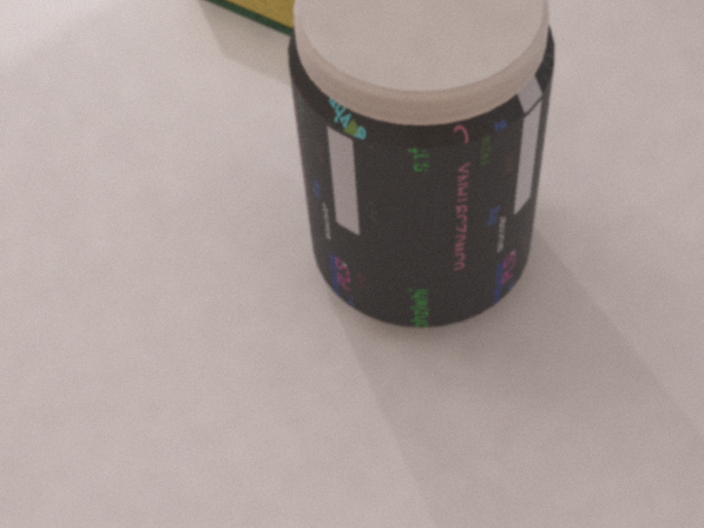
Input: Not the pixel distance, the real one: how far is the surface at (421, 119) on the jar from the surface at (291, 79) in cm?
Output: I get 5.3 centimeters.
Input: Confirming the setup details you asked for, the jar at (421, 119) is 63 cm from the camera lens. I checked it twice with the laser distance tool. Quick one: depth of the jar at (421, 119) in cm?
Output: It's 63 centimeters.
